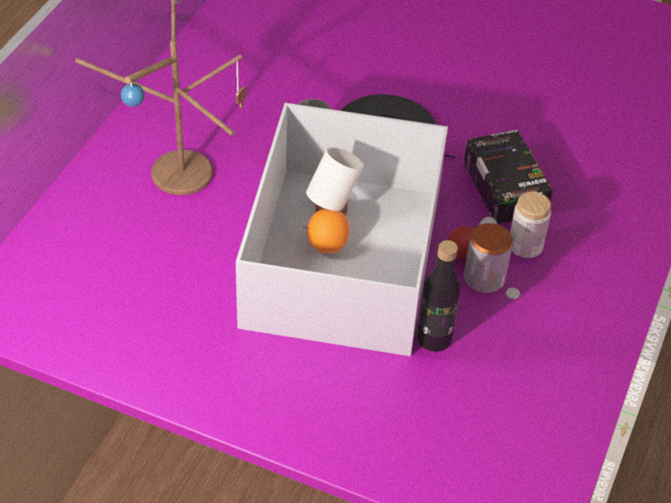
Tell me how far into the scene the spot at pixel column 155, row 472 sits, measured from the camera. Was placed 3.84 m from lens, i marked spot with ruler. 3.84 m
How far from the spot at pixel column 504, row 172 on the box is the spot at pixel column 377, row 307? about 0.57 m
